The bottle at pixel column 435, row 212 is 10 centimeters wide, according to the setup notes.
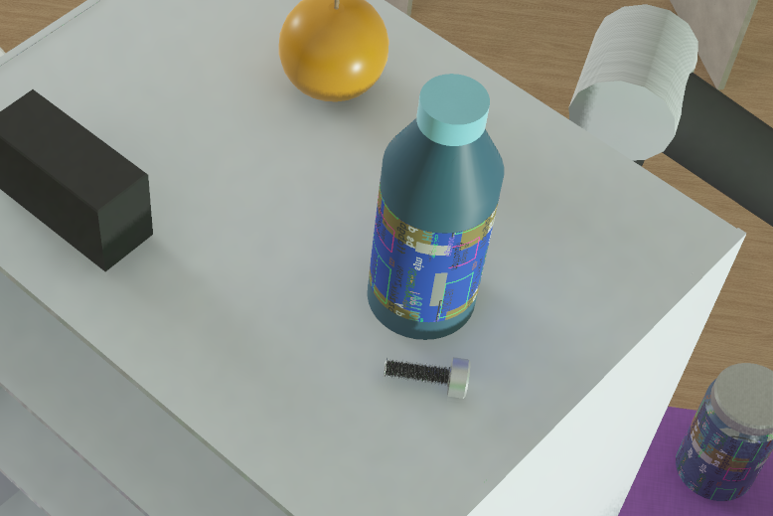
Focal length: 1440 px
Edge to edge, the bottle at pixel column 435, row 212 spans 10 centimeters.
